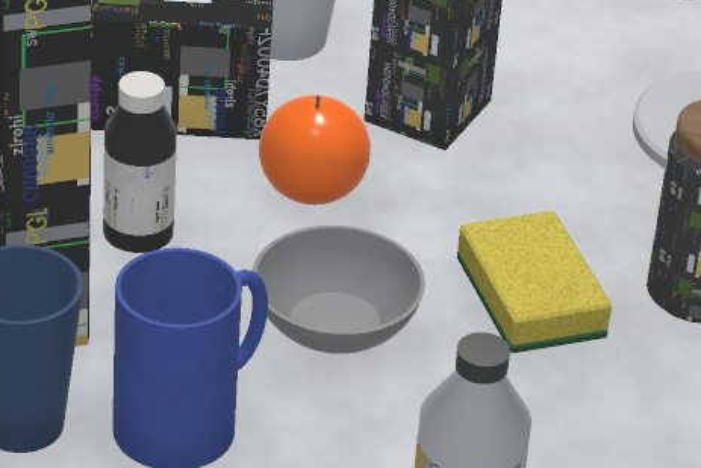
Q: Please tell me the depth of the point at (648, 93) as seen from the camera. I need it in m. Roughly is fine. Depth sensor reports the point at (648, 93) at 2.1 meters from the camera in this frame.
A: 2.1 meters
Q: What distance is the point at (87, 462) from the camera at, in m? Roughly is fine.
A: Approx. 1.8 meters
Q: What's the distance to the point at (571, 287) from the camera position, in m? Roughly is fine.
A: Approx. 1.9 meters
